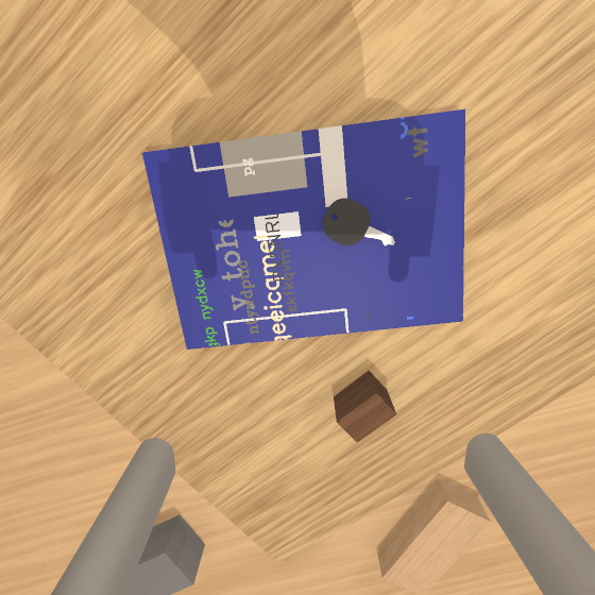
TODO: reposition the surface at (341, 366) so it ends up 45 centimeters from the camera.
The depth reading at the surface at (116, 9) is 20 centimeters.
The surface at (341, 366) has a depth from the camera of 27 centimeters.
